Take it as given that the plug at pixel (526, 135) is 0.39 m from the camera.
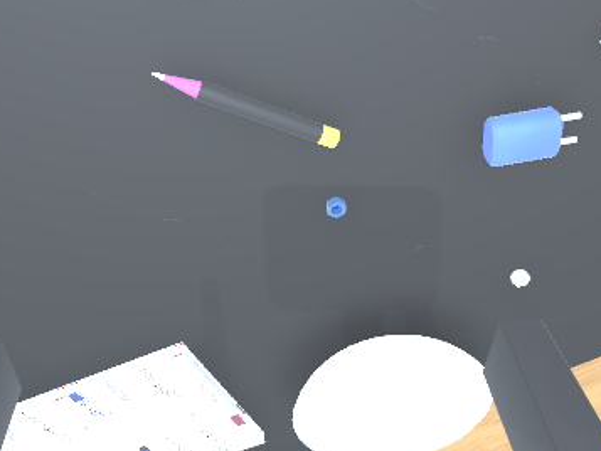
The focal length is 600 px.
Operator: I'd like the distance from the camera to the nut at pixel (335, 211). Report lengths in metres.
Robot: 0.439 m
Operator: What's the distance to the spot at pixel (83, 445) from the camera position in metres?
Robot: 0.584 m
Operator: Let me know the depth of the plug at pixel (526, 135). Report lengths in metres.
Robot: 0.39 m
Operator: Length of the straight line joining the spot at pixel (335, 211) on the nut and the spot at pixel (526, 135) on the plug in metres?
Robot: 0.138 m
